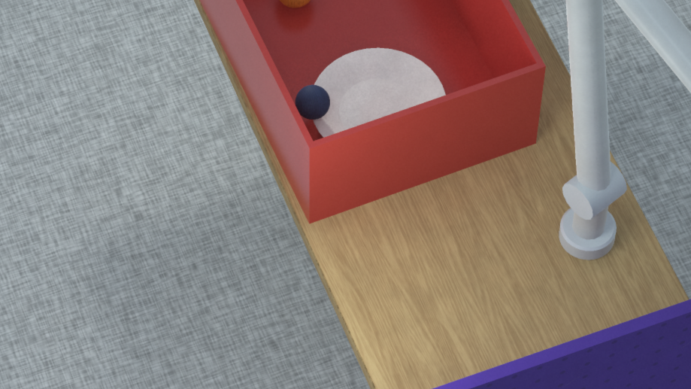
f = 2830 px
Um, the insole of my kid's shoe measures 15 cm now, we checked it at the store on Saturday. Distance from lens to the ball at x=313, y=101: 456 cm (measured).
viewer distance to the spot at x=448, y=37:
472 cm
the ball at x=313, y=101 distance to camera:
456 cm
